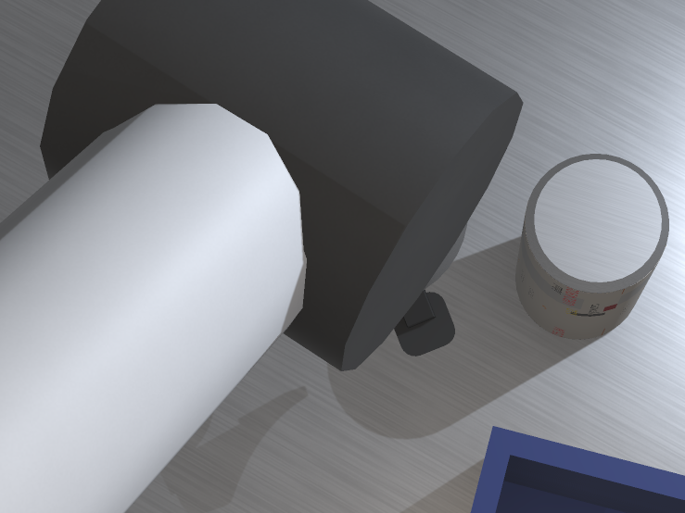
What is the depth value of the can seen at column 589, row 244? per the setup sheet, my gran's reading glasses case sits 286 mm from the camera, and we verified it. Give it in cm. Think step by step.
Real span ~ 6.3 cm
Endpoints: (526, 212), (648, 278)
Span in the image = sqrt((648 - 526)**2 + (278 - 212)**2) = 139 px
Focal length ~ 1550 px
Depth = focal length * real span / span in the image = 1550 * 6.3 / 139 = 70.3 cm
